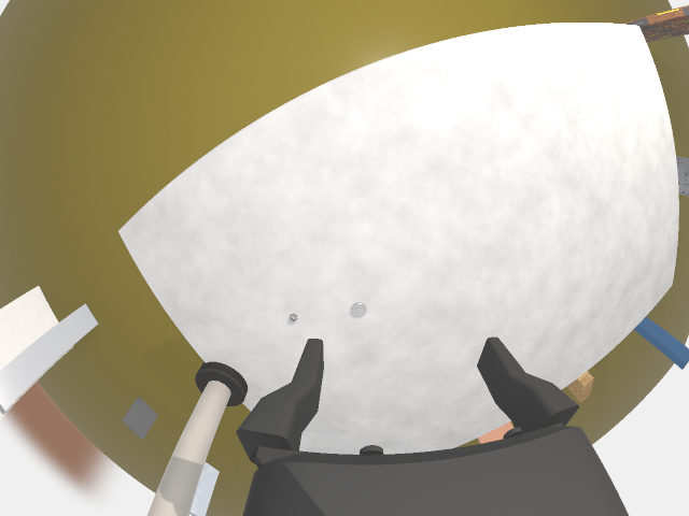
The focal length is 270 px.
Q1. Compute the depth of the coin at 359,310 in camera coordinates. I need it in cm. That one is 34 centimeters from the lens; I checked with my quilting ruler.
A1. 34 centimeters

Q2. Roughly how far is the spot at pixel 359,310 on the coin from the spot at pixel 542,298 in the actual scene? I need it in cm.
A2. 29.5 centimeters

